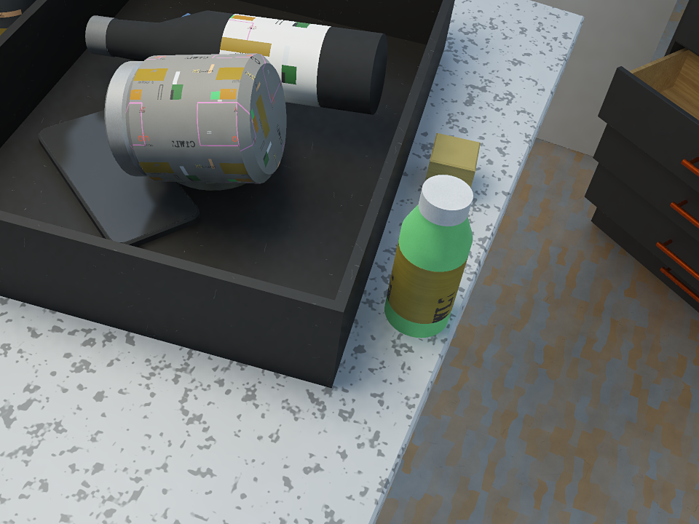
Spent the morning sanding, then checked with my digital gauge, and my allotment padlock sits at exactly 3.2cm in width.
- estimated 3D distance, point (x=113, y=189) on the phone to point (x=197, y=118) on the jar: 12.4cm
